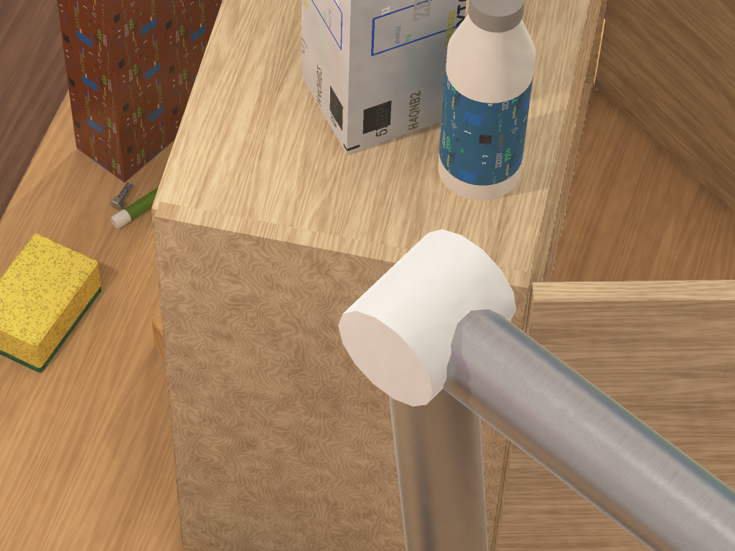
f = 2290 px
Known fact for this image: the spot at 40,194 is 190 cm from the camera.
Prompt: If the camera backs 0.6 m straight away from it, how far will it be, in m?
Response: That comes to 2.5 m.

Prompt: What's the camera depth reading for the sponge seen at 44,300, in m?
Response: The camera is 1.79 m from the sponge seen at 44,300.

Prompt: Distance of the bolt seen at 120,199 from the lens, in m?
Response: It's 1.89 m away.

